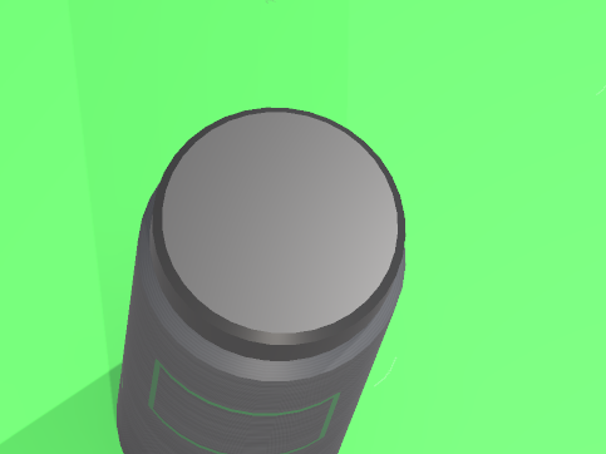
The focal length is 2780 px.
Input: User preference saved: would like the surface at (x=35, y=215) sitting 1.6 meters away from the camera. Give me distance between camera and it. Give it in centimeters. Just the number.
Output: 75.8
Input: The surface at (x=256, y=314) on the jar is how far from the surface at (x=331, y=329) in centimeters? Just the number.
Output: 1.6
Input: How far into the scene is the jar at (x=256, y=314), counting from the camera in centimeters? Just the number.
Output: 59.4
